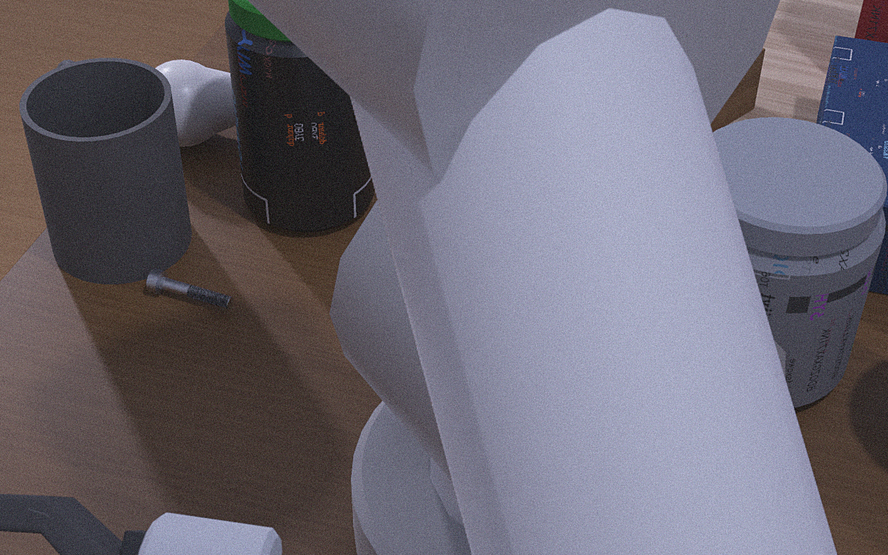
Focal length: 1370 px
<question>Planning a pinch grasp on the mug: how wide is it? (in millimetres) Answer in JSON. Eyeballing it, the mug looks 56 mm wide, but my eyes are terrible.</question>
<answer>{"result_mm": 65}</answer>
